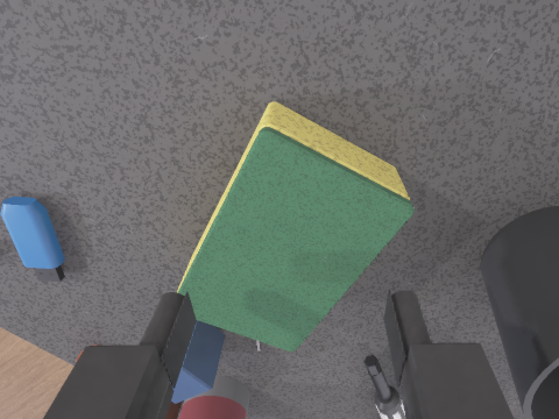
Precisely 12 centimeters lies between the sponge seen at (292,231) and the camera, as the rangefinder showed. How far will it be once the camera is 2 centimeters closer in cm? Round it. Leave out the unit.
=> 10
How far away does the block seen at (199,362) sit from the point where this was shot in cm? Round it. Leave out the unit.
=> 17
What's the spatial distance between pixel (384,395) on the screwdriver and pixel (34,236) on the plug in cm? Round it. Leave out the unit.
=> 19
